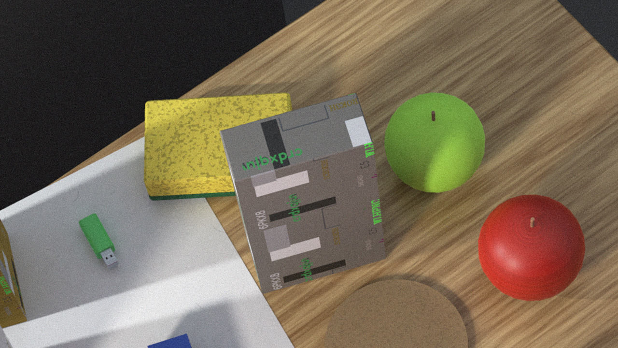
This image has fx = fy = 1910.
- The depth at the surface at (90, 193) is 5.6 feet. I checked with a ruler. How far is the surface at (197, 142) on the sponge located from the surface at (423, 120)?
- Straight line: 0.7 feet.
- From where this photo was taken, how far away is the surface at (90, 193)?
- It's 5.6 feet away.
